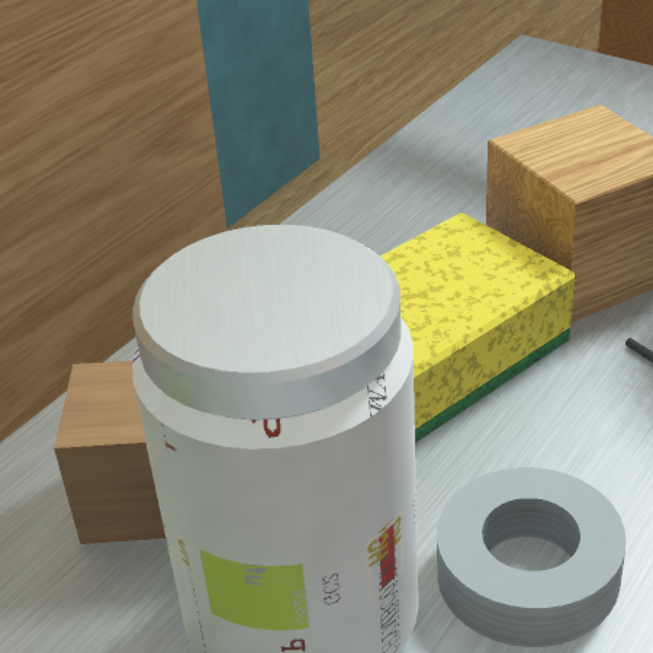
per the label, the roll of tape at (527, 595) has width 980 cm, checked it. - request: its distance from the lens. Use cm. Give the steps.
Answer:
980 cm can't be right, so I'll go by the picture.
Actual size ≈ 5.9 cm
Opposite edges: (437, 557), (623, 557)
Size in the image = 623 - 437 = 186 px
Focal length ≈ 1210 px
Depth = focal length × actual size / size in the image = 1210 × 5.9 / 186 = 38.4 cm
